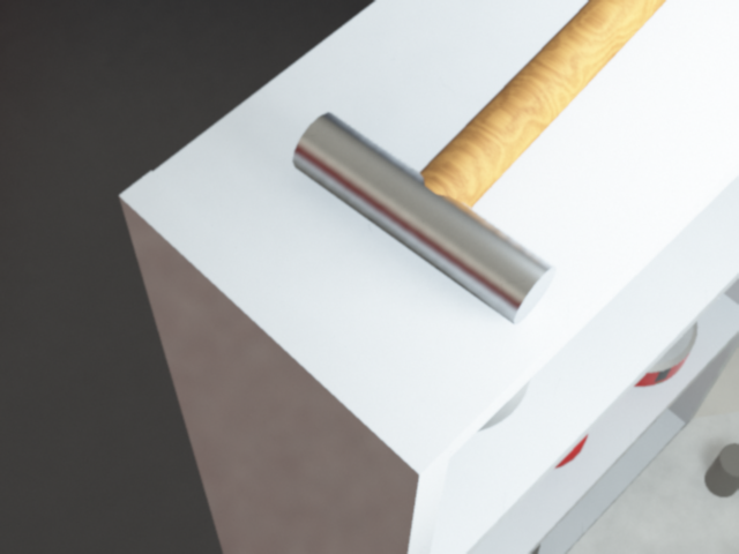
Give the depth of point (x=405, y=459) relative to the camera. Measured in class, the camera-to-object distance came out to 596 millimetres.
596 millimetres.
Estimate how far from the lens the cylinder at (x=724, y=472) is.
1474 millimetres.
